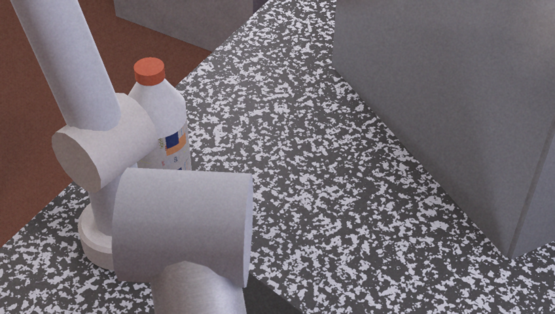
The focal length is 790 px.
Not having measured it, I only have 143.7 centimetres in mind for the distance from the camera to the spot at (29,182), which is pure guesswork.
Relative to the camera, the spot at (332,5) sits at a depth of 117.1 centimetres.
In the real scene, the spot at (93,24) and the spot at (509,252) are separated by 205.3 centimetres, point to point.
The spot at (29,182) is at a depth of 209 centimetres.
